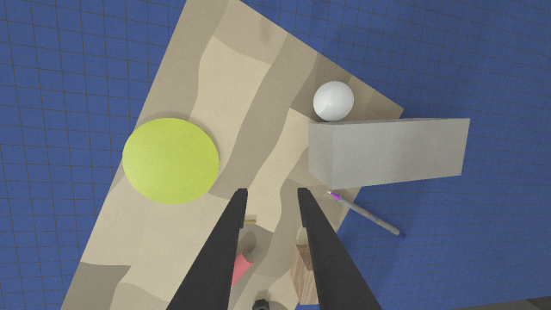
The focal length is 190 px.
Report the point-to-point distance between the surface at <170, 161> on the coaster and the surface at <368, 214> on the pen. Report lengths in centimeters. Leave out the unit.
24.4

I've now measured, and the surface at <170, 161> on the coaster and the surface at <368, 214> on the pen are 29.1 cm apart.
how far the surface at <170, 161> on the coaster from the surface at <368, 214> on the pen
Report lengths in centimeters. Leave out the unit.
29.1

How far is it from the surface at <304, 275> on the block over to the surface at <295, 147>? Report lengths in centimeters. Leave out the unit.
17

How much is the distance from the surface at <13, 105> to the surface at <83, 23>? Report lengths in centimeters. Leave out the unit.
11.1

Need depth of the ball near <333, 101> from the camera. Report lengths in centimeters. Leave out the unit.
21.3

